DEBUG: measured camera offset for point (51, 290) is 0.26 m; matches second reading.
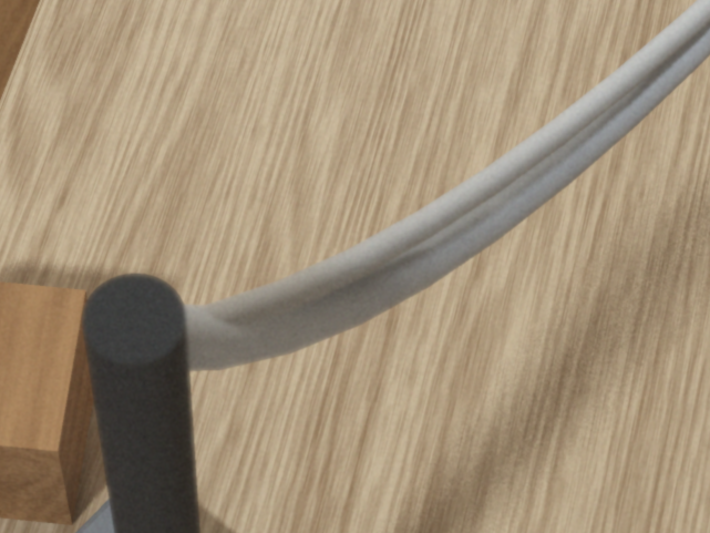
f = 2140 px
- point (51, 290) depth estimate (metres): 0.26
